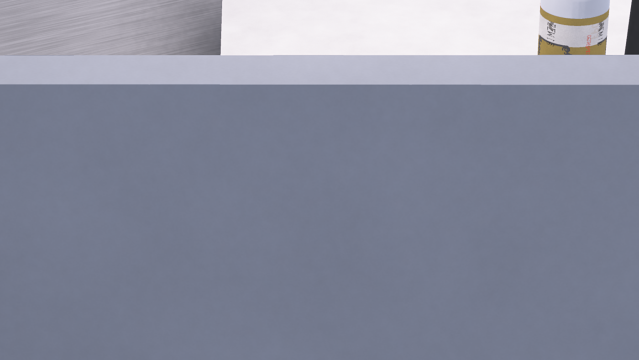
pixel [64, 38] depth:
791 mm
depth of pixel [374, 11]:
1159 mm
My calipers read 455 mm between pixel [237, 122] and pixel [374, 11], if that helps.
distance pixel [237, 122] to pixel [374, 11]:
455 mm
